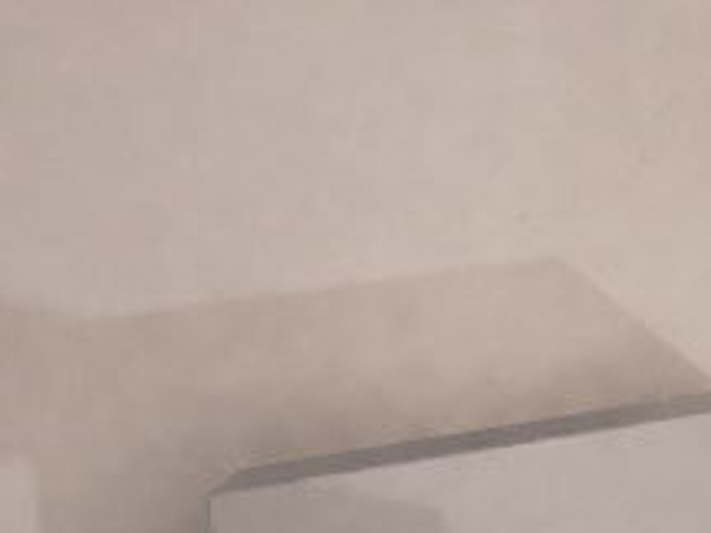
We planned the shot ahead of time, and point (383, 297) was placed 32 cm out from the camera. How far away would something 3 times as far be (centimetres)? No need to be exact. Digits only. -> 96
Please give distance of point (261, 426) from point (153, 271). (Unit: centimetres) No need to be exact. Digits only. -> 5
